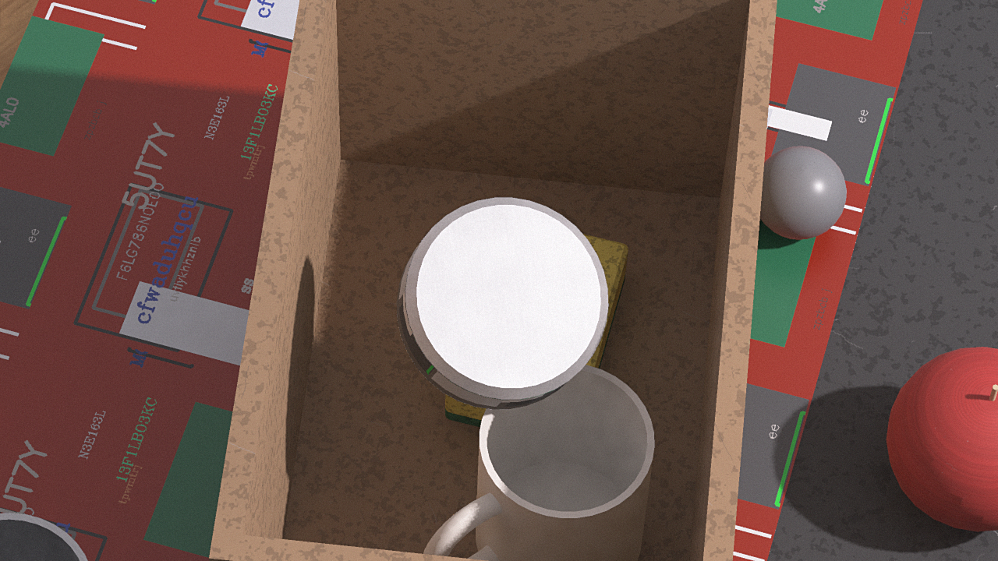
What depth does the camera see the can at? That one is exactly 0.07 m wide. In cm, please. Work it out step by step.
Real span ≈ 7.0 cm (from the question)
Opposite edges: (422, 240), (583, 368)
Span in the image = √((583 - 422)² + (368 - 240)²) = 206 px
Focal length ≈ 3520 px
Distance from the camera = focal length × real span / span in the image = 3520 × 7.0 / 206 = 119.6 cm
